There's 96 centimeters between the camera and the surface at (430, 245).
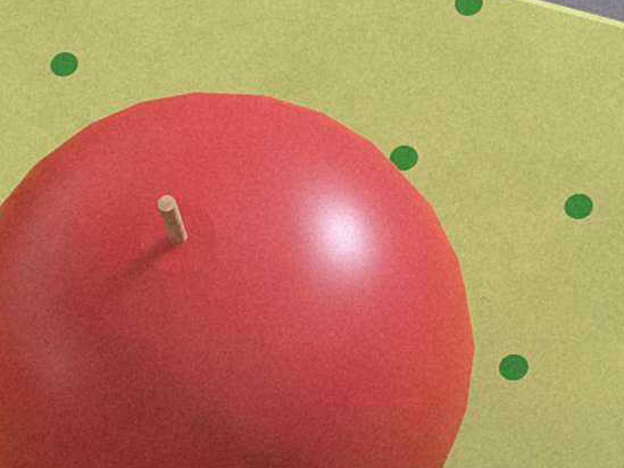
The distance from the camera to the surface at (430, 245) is 96 centimeters.
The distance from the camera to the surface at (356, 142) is 96.6 centimeters.
